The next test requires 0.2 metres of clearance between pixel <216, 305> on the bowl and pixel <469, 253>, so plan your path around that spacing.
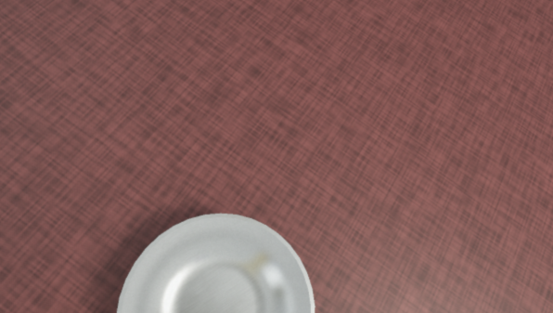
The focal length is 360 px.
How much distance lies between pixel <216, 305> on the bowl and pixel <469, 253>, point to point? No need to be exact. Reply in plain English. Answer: A straight line from pixel <216, 305> on the bowl to pixel <469, 253> would be 0.25 metres long.
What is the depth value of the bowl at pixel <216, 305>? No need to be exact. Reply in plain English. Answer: The bowl at pixel <216, 305> is at a depth of 0.29 metres.
